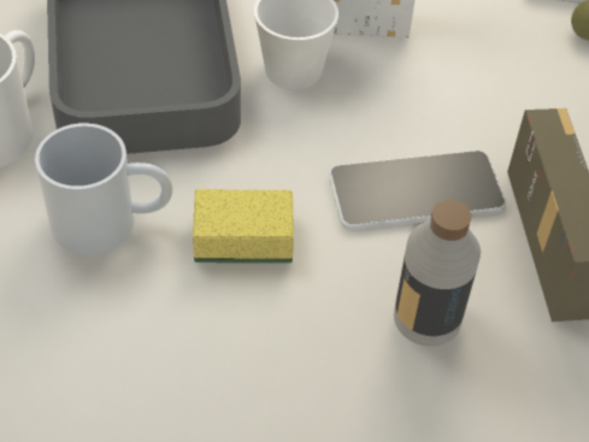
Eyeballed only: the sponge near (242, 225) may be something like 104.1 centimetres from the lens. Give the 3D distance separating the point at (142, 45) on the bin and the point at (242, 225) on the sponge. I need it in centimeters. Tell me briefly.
Estimated: 28.5 centimetres.
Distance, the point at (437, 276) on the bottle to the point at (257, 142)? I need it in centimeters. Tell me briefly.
Straight line: 28.3 centimetres.
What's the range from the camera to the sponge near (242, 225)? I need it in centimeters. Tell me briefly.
I'd estimate 91.9 centimetres.
